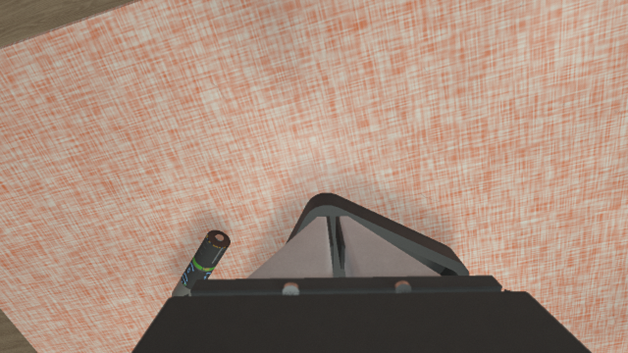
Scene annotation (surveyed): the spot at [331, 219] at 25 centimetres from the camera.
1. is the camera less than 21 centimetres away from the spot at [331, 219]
nope
